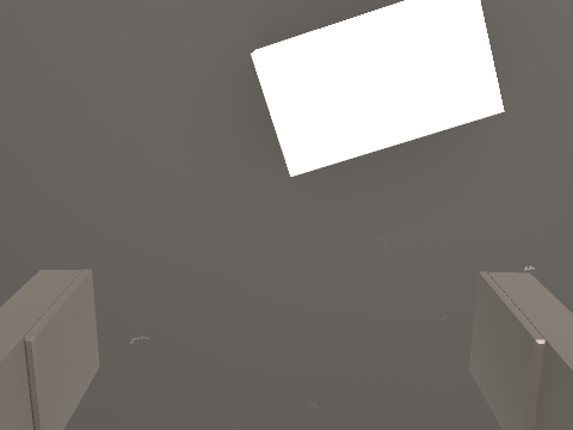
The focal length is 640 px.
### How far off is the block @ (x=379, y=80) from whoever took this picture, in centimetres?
Around 20 cm.

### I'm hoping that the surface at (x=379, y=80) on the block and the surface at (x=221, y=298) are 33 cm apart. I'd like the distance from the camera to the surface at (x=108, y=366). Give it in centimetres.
Around 25 cm.

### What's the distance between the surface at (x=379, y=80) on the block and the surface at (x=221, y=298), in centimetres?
Around 10 cm.

